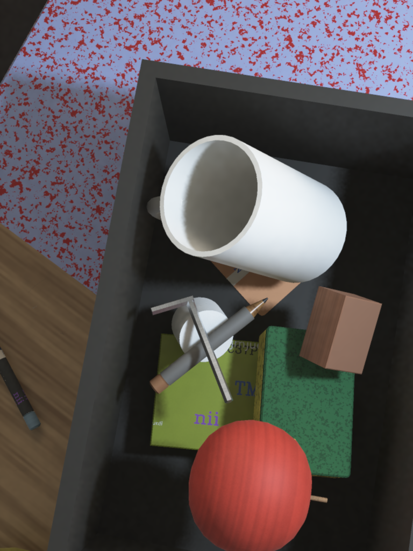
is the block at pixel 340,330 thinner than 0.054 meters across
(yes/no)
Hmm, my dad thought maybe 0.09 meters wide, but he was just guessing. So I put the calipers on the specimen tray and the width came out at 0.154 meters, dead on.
Yes.
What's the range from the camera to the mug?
~0.52 meters.
